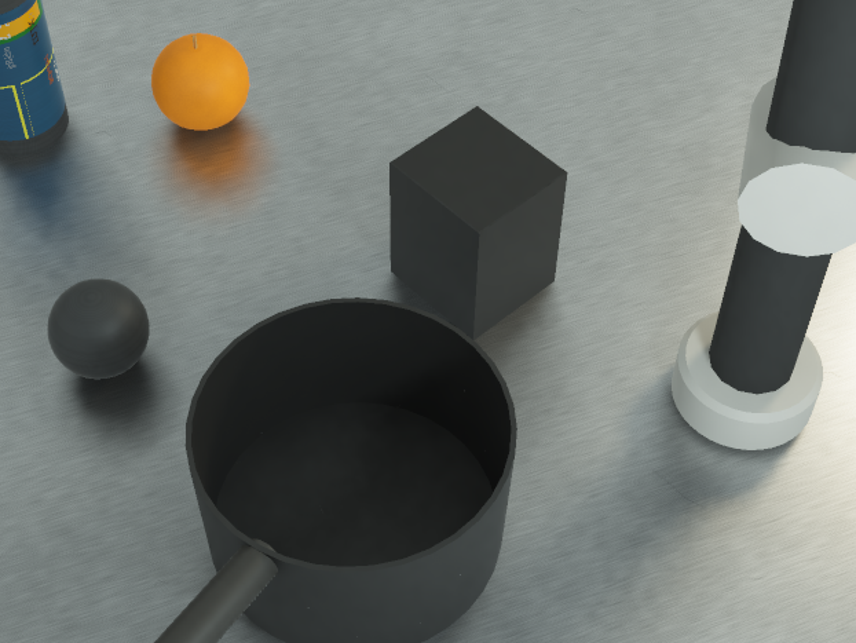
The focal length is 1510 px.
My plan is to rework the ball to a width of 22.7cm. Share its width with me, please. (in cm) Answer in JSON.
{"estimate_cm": 5.8}
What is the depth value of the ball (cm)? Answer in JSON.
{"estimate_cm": 87.2}
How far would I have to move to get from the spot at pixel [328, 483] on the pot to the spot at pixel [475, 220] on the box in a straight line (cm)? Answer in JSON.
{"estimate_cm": 17.1}
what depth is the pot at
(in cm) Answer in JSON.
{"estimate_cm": 86.2}
